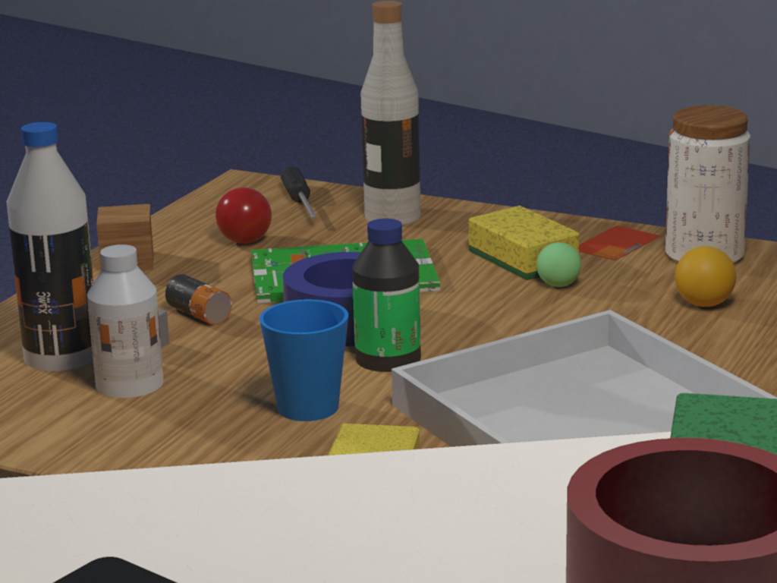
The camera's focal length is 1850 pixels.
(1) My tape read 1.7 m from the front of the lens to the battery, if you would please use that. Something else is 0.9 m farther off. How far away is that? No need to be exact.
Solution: 2.6 m
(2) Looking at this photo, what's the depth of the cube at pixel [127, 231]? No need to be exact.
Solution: 1.8 m
